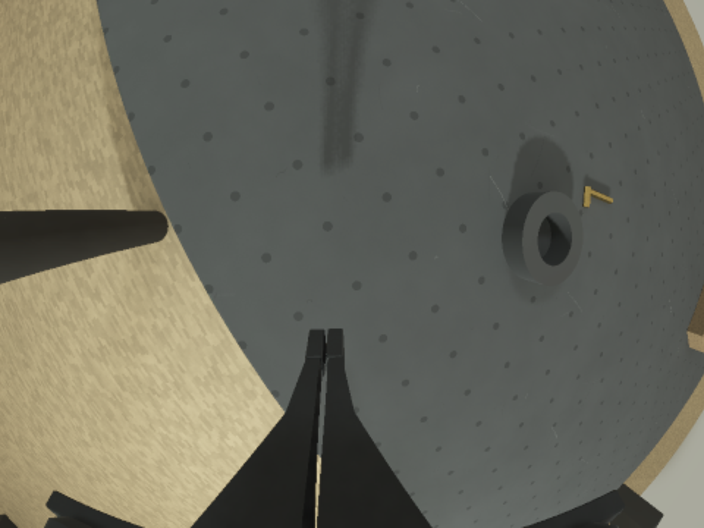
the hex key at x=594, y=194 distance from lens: 184 millimeters
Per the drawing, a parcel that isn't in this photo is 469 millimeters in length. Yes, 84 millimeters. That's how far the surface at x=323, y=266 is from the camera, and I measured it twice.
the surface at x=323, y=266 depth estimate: 84 millimeters
